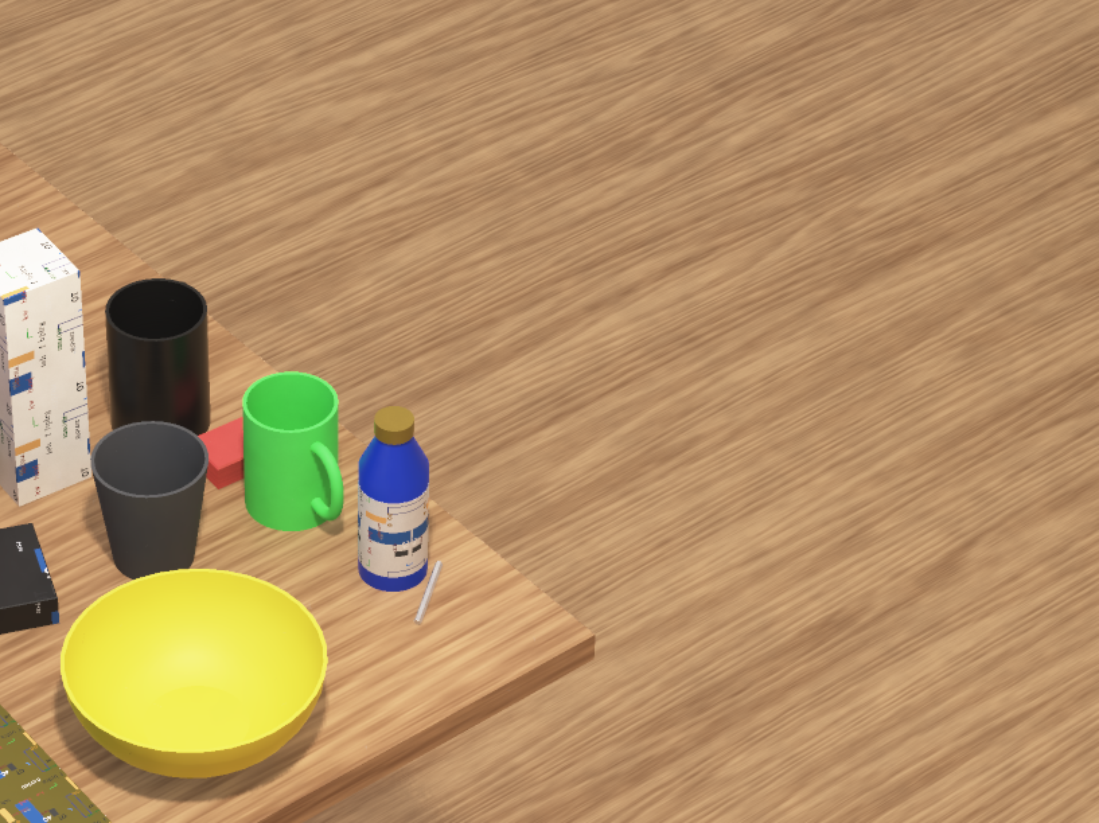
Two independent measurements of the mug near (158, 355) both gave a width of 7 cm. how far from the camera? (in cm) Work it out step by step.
Physical size: about 7.0 cm (as stated)
Opposite edges: (108, 359), (207, 356)
Apparent size = sqrt((207 - 108)^2 + (359 - 356)^2) = 99 px
Focal length: about 3810 px
Depth = focal length * physical size / apparent size = 3810 * 7.0 / 99 = 269.4 cm
